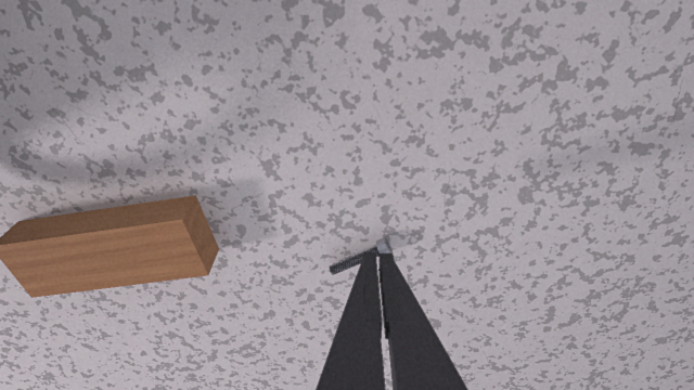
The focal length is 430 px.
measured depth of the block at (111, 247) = 18.1 cm
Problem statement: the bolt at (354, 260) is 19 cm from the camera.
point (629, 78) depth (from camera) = 15.1 cm
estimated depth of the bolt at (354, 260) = 19 cm
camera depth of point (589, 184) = 17.5 cm
